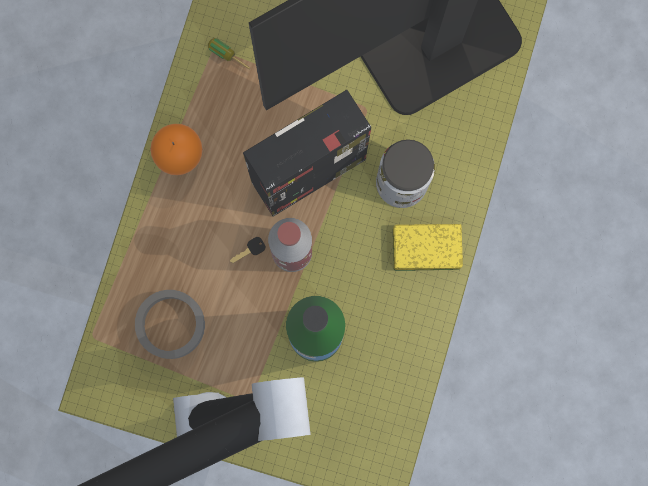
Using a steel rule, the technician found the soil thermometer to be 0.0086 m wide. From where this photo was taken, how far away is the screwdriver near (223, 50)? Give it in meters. 1.77
